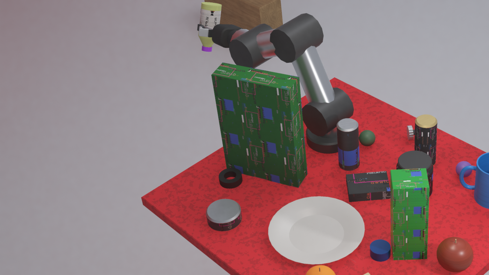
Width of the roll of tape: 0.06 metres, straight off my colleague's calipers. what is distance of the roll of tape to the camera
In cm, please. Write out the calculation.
Actual size = 6.0 cm (your figure)
Endpoints: (219, 180), (241, 176)
Size in pixels = √((241 − 219)² + (180 − 176)²) = 22 px
Focal length ≈ 820 px
Distance from the camera = focal length × actual size / size in pixels = 820 × 6.0 / 22 = 223.6 cm
